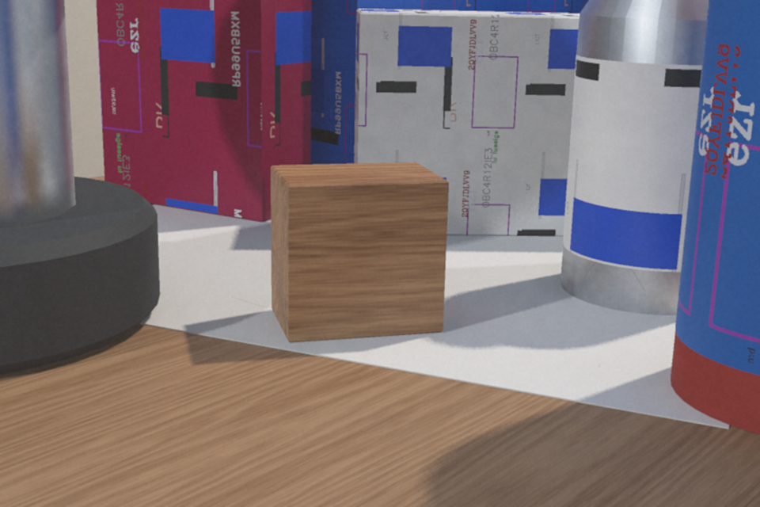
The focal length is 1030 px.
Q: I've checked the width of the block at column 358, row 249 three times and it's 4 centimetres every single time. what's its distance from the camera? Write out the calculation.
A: True span ≈ 4.0 cm, as given
Opposite edges: (272, 253), (446, 251)
Span in pixels = √((446 − 272)² + (253 − 251)²) = 174 px
Distance = focal length × true span ÷ span in pixels = 1030 × 4.0 ÷ 174 = 23.7 cm
